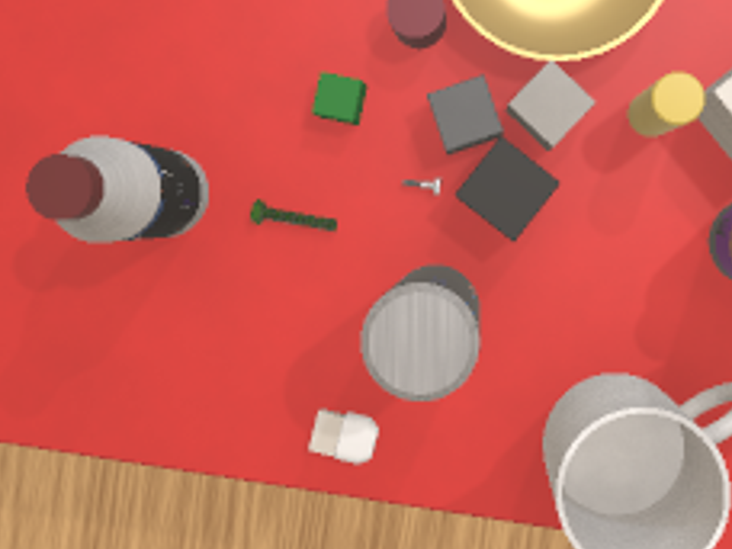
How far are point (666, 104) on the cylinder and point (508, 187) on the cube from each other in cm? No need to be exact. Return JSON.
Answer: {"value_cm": 9}
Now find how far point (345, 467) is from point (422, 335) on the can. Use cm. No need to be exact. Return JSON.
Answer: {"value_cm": 18}
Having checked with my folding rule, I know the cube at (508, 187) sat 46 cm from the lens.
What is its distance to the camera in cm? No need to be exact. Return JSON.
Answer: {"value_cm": 46}
